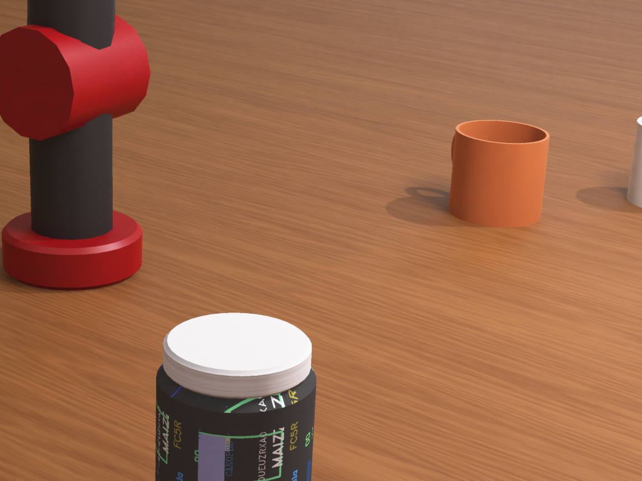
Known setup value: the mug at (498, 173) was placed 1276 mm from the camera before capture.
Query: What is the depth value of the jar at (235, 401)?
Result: 667 mm
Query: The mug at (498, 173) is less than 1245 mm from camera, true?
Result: Nope
